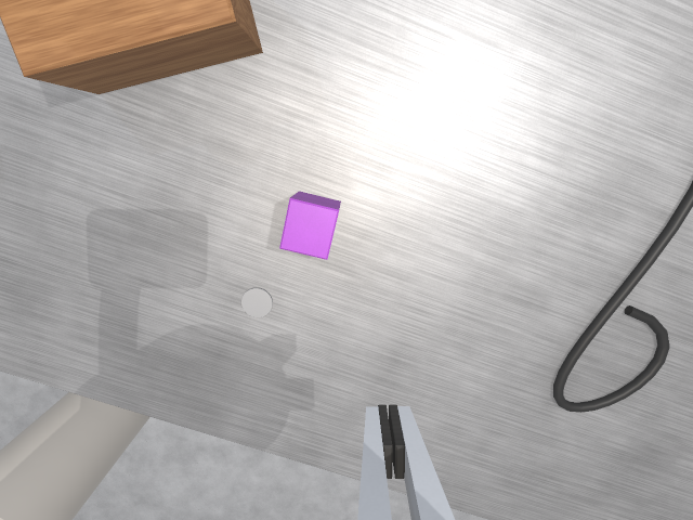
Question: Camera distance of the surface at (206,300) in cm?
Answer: 26.3

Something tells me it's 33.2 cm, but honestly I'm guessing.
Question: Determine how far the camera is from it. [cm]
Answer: 26.3

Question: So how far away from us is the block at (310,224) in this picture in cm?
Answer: 20.7

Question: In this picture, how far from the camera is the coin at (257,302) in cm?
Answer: 26.1

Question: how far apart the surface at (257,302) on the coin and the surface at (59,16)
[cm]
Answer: 17.4

